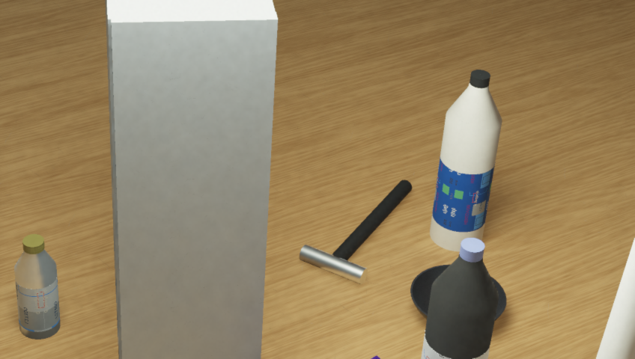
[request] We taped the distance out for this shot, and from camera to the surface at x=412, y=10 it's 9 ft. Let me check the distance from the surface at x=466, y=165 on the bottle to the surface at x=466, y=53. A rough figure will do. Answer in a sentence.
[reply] It comes to 2 ft.
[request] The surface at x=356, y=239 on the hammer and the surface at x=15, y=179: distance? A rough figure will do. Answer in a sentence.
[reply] I get 2 ft.
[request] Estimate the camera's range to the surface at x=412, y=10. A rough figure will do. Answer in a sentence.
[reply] No need to estimate: it's 9 ft.
